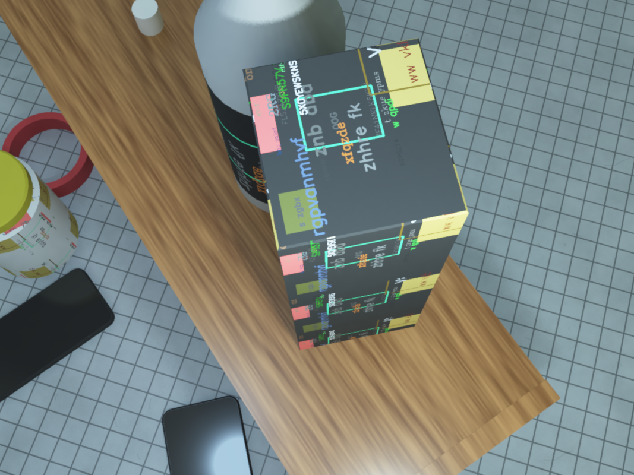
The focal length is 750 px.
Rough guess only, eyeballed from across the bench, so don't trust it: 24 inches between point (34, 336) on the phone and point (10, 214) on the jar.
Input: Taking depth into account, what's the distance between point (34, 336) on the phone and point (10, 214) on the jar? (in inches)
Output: 6 inches
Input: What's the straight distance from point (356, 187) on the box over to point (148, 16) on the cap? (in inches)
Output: 11 inches
